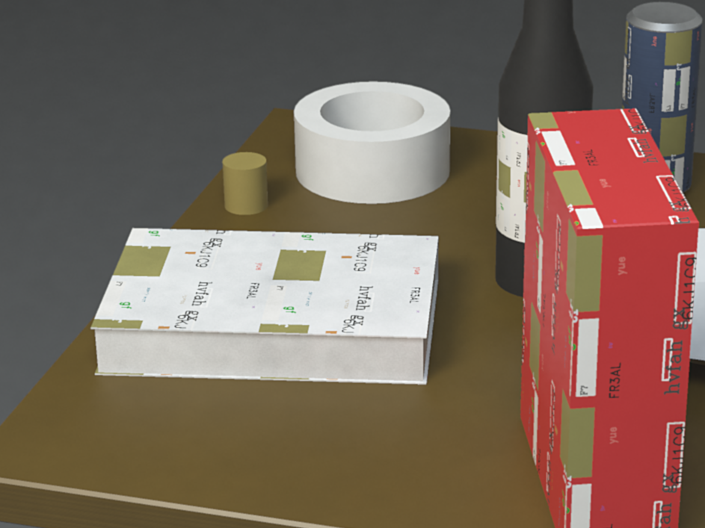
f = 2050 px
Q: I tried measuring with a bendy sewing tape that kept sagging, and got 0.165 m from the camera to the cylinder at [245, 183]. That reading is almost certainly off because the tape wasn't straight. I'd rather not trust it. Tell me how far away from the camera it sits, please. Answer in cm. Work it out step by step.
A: Physical size ≈ 3.0 cm
Edges: (223, 184), (266, 182)
Size in pixels = sqrt((266 - 223)^2 + (184 - 182)^2) = 43 px
Distance from the camera = focal length * physical size / size in pixels = 2050 * 3.0 / 43 = 143.0 cm
